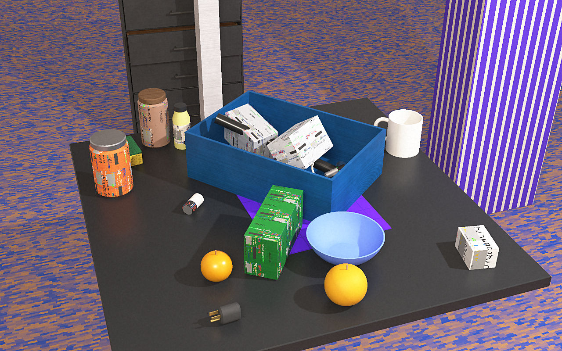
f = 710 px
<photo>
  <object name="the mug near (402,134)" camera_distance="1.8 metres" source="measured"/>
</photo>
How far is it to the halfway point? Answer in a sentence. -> That would be 0.9 metres.
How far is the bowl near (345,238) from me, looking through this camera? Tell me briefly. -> 1.53 metres.
